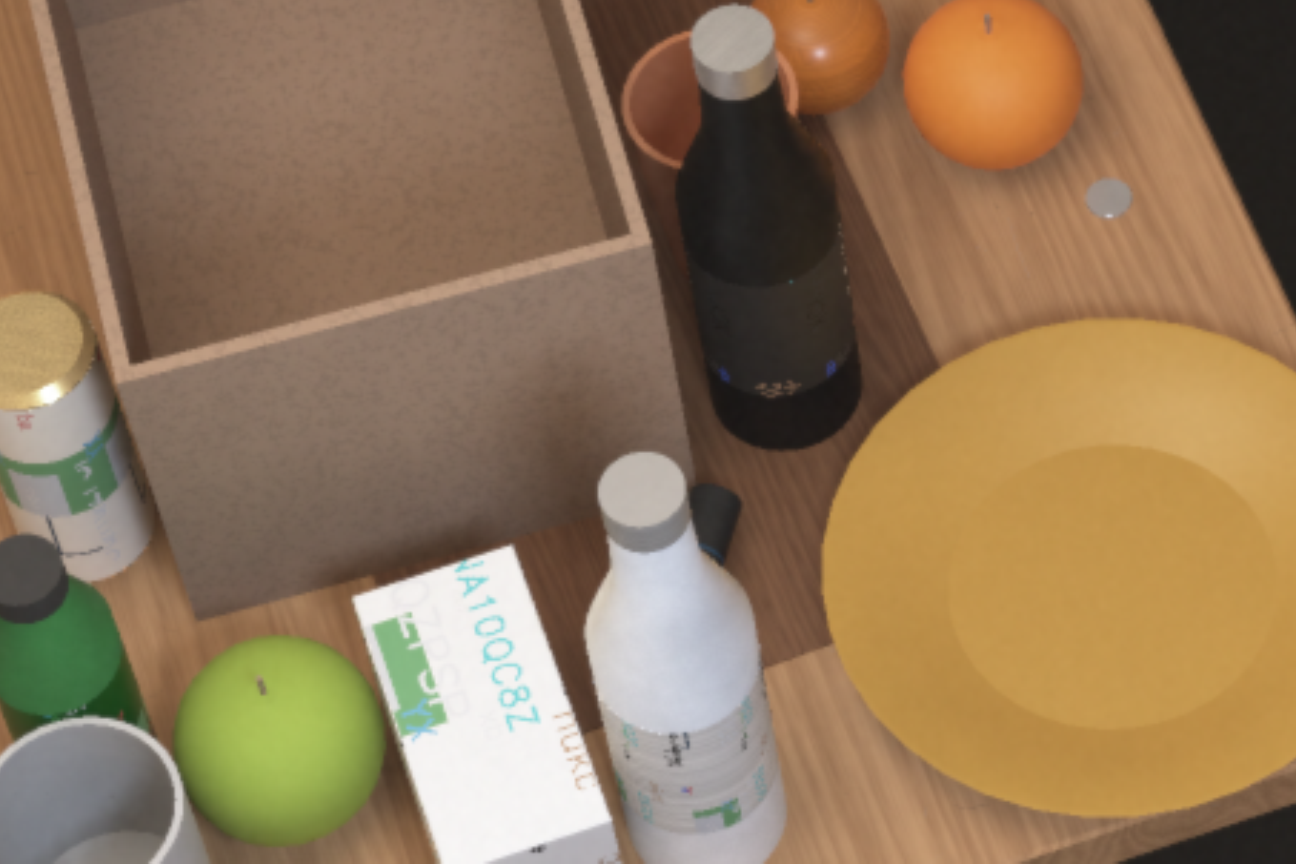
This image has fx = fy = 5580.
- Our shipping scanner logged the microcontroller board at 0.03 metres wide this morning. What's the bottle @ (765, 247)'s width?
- 0.06 metres.
